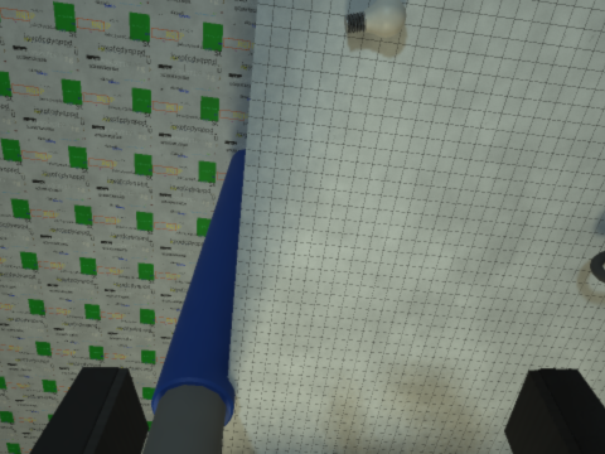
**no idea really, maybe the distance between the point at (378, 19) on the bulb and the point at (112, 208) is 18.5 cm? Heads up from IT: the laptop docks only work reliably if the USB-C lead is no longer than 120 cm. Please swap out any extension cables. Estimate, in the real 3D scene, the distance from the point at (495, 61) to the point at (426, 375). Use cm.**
33.1 cm

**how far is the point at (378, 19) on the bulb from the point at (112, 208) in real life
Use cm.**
111 cm

